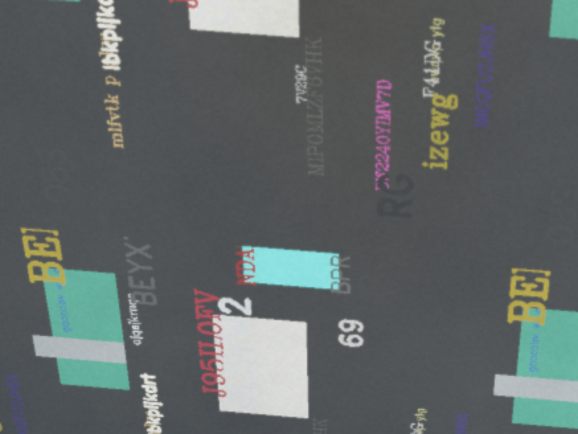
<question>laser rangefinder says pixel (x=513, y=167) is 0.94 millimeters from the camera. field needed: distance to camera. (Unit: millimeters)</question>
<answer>I think there's been a mix-up: it looks like 265 millimeters, not 0.94 millimeters.</answer>
